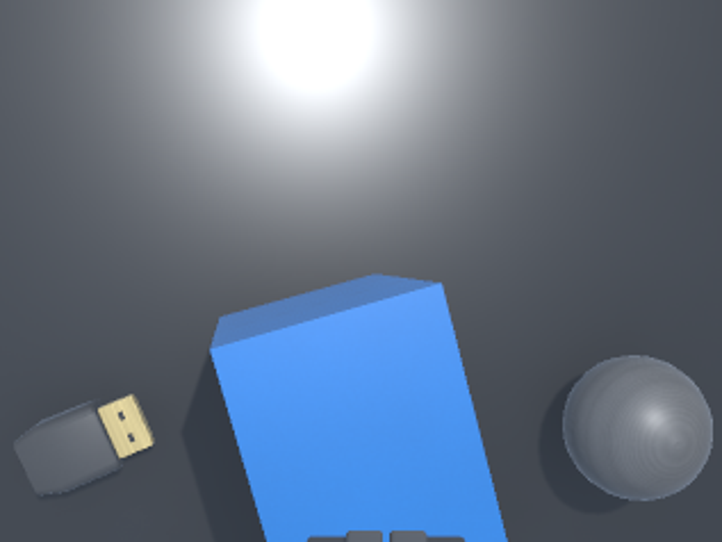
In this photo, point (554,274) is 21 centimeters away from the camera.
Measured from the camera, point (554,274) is 21 centimeters away.
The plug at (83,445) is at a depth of 17.9 centimeters.
